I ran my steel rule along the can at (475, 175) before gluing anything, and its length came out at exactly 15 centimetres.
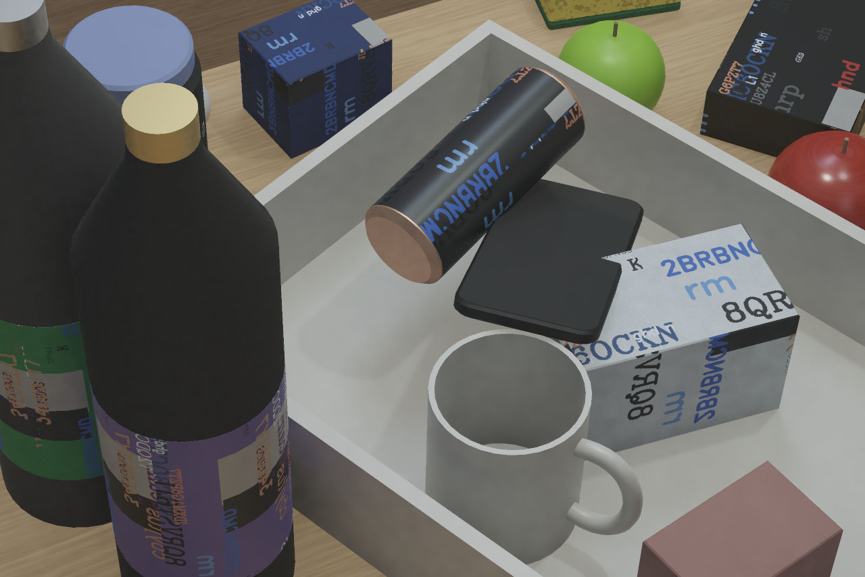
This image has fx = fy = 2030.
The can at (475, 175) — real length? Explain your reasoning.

Actual size ≈ 15.0 cm (your figure)
No estimate is needed, so the answer is 15.0 cm.
